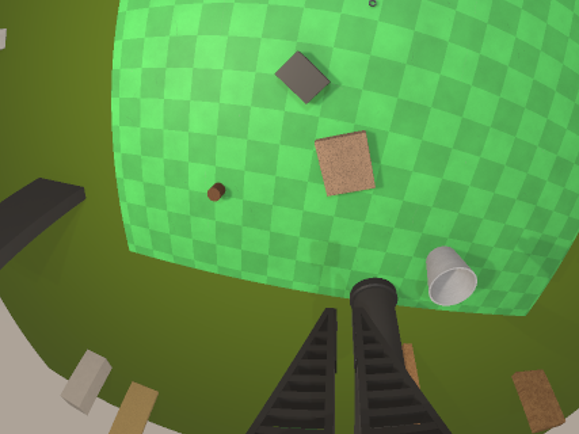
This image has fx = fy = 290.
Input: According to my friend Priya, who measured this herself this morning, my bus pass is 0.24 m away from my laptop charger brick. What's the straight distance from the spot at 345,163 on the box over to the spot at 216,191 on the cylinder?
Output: 0.2 m.
